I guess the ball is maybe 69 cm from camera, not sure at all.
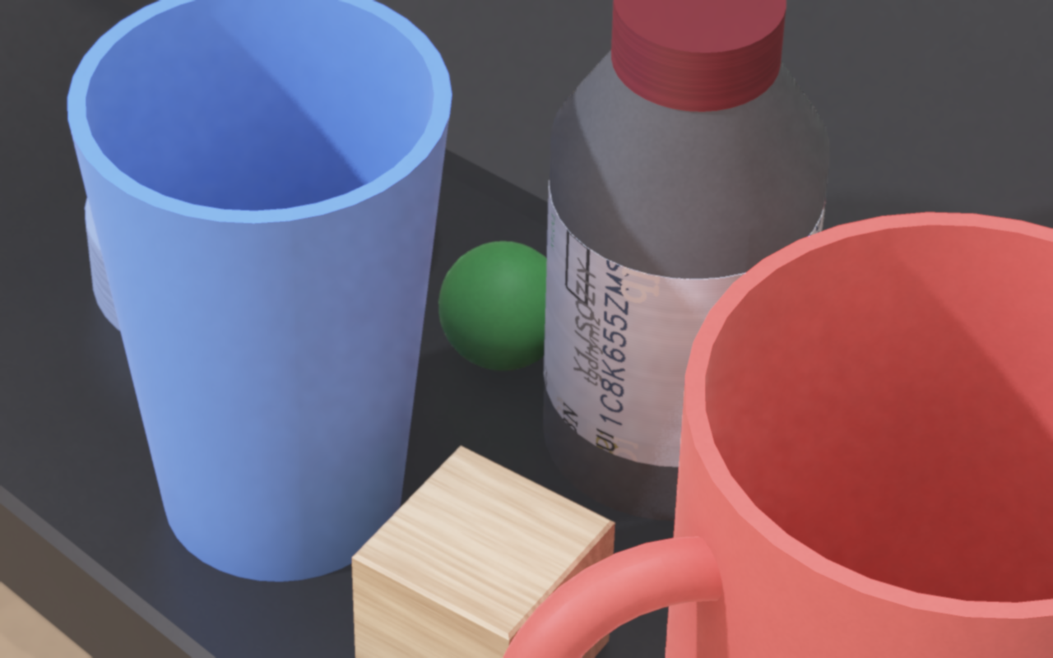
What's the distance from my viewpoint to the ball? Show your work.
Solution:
True size ≈ 2.1 cm
Endpoints: (438, 304), (544, 307)
Size in pixels = sqrt((544 - 438)^2 + (307 - 304)^2) = 106 px
Focal length ≈ 3060 px
Depth = focal length * true size / size in pixels = 3060 * 2.1 / 106 = 60.6 cm
